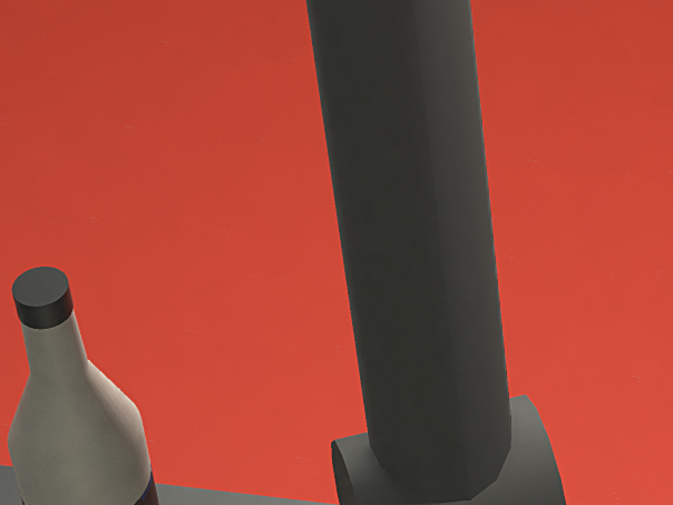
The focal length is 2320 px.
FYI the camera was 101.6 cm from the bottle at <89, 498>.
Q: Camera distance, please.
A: 101.6 cm.
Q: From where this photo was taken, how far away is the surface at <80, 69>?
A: Around 231 cm.
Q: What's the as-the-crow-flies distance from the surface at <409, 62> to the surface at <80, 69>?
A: Around 144.6 cm.
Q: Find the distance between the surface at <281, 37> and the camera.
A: Around 232.2 cm.
